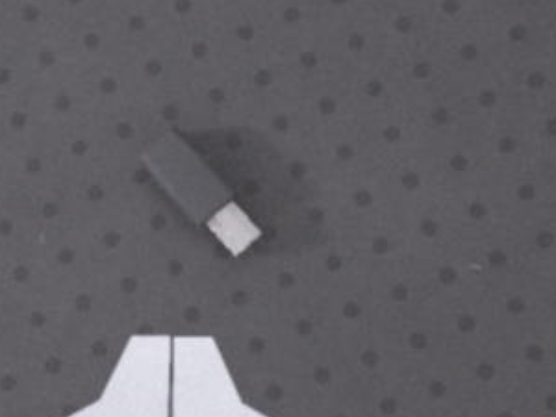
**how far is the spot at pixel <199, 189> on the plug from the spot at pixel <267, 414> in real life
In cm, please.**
around 8.1 centimeters

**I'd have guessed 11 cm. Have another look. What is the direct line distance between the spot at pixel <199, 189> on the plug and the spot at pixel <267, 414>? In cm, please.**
around 8.1 centimeters

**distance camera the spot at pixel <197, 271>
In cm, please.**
around 31.3 centimeters

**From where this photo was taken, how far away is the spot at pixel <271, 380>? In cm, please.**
around 31 centimeters

